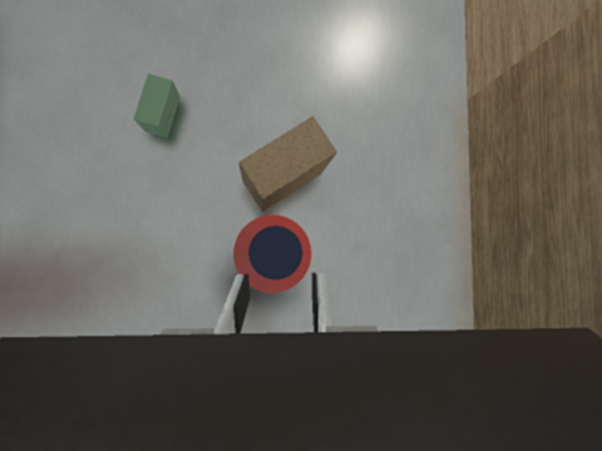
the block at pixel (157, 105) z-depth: 35.3 cm
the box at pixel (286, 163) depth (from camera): 30.8 cm
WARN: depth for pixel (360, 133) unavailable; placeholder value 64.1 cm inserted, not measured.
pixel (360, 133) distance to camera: 40.7 cm
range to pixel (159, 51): 39.2 cm
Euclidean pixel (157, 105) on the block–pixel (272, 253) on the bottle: 21.4 cm
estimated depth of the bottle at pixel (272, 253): 21.9 cm
